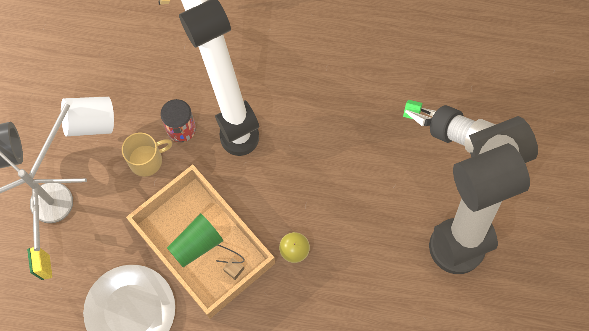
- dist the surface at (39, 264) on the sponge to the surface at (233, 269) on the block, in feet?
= 1.4
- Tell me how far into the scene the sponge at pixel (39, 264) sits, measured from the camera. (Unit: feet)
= 5.6
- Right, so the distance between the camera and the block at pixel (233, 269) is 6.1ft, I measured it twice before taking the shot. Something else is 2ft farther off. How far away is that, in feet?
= 8.1
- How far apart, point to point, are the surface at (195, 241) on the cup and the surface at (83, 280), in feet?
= 1
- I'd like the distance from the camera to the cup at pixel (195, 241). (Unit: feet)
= 6
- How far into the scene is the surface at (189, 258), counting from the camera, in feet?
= 6
